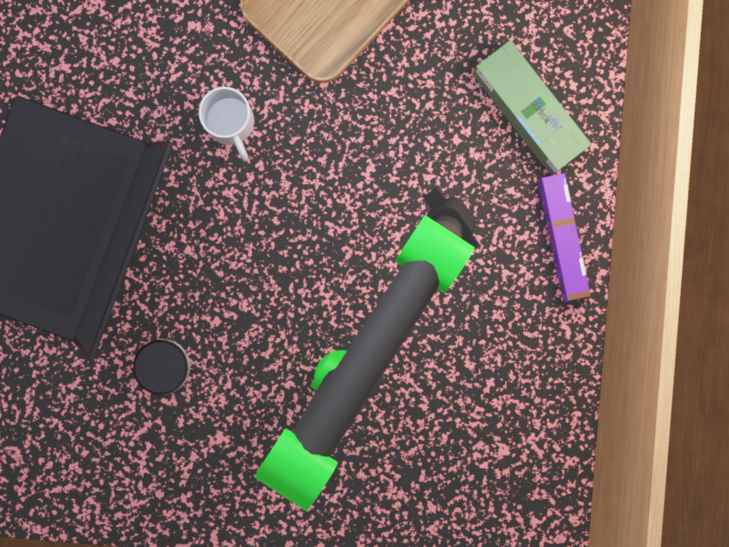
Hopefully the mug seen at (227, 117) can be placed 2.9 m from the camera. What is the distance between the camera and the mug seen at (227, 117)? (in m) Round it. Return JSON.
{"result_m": 2.1}
